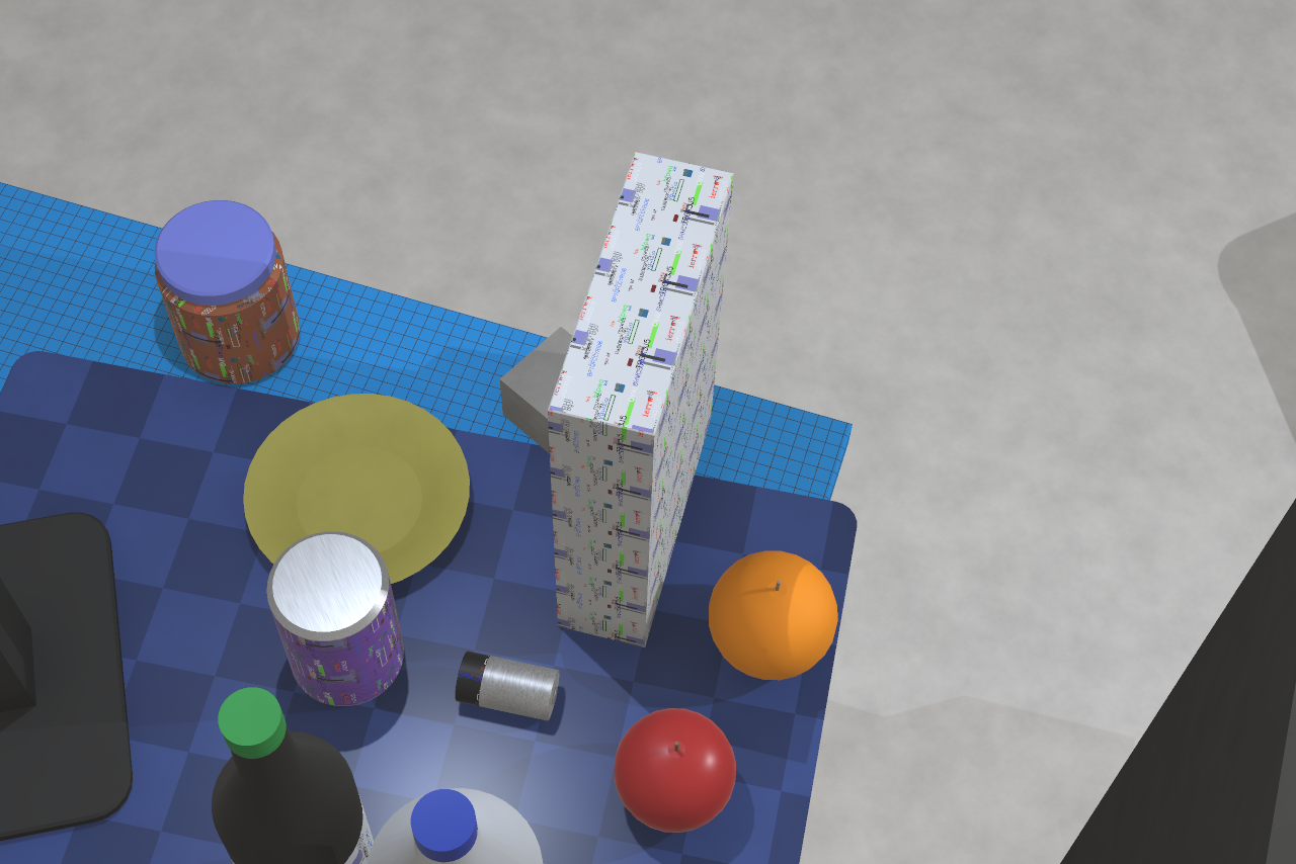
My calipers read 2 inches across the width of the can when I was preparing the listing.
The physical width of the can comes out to 2 inches.
